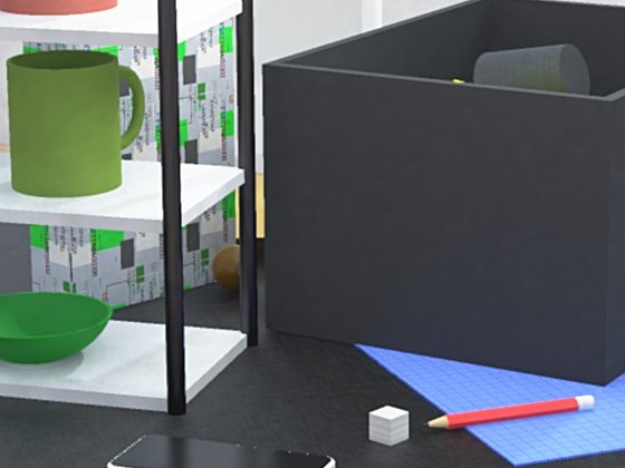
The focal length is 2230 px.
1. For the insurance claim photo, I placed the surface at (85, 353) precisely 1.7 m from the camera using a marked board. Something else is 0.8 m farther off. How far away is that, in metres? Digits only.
2.5
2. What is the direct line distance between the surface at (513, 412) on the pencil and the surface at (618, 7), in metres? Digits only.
0.5
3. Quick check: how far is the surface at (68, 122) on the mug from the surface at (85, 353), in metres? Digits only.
0.2
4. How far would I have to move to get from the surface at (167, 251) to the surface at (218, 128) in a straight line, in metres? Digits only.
0.3
